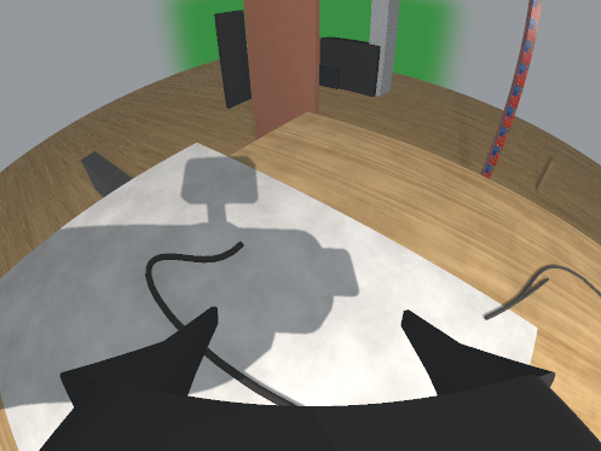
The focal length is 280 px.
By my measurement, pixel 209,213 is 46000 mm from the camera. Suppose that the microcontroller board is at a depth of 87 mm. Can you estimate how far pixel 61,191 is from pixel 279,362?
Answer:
2536 mm
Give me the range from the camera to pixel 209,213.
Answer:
That 46000 mm doesn't fit this picture. I'd estimate 314 mm.
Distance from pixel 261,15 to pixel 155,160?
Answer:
1396 mm
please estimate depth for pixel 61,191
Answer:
1739 mm
